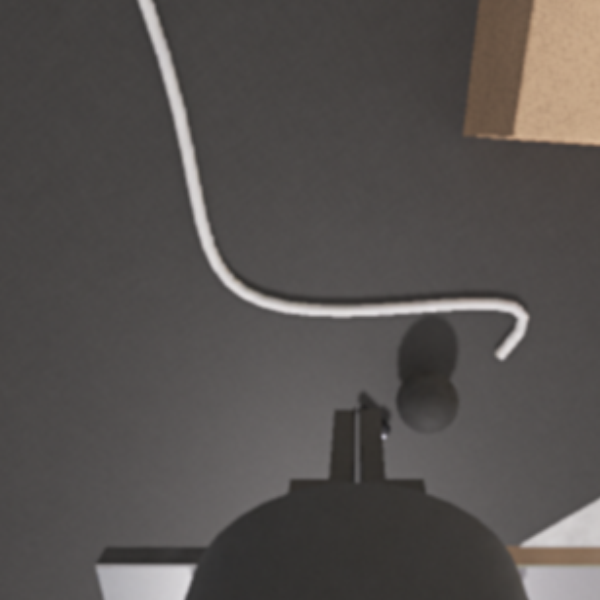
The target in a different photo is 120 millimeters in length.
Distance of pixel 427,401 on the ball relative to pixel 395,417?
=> 55 millimeters
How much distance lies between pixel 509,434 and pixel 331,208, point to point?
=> 215 millimeters
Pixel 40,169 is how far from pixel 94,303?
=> 89 millimeters
